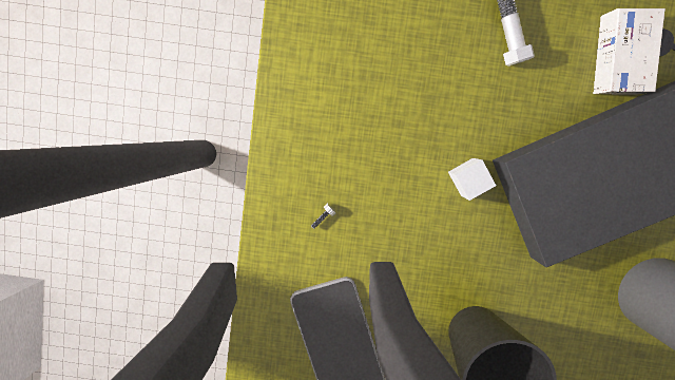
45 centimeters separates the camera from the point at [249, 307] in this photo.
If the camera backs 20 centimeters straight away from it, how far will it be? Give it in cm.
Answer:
That comes to 65 centimeters.
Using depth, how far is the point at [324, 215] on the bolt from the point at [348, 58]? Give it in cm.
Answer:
I get 16.3 centimeters.
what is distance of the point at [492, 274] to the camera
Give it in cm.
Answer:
Depth: 44 centimeters.
